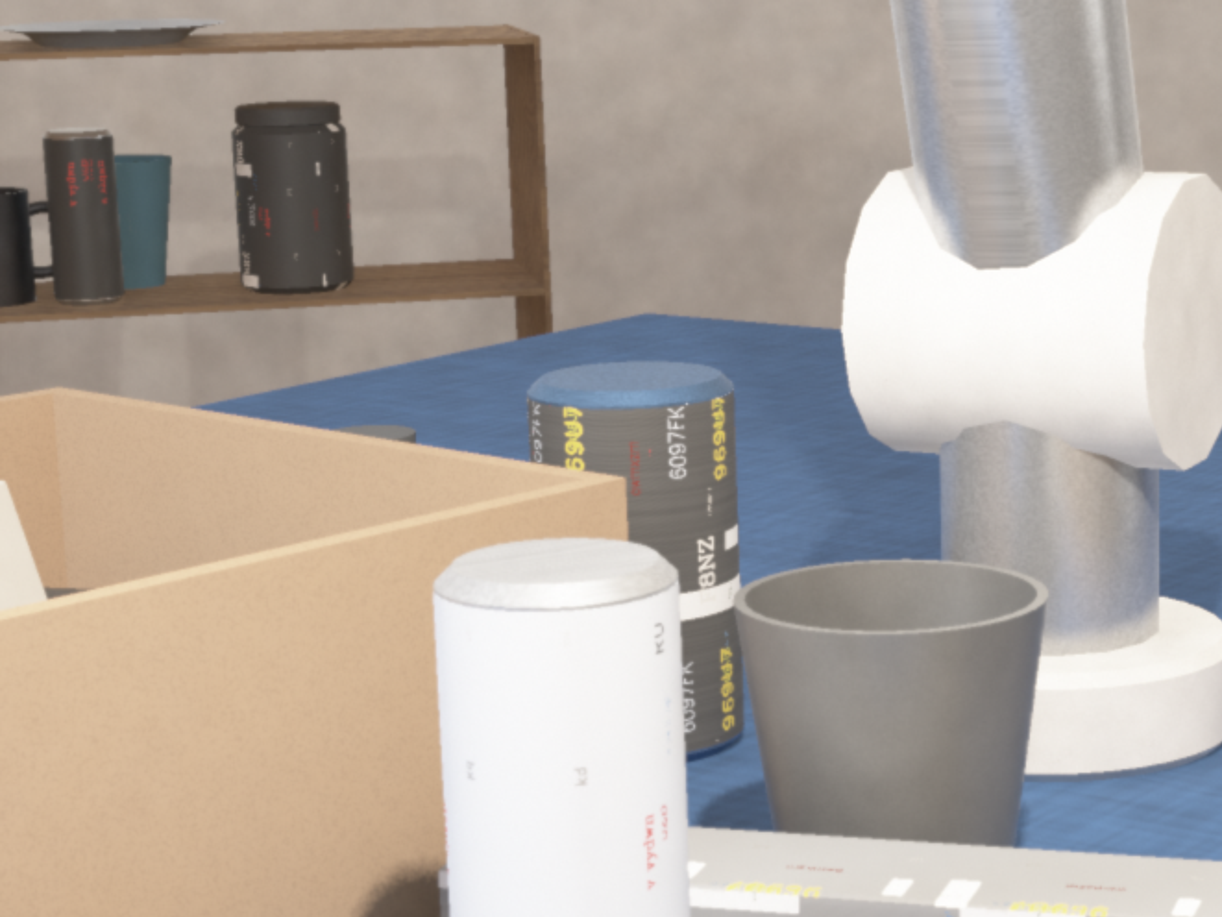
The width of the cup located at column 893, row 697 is 7.5 centimetres.
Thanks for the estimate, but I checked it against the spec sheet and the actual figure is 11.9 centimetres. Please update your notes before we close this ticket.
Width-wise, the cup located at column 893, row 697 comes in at 11.9 centimetres.
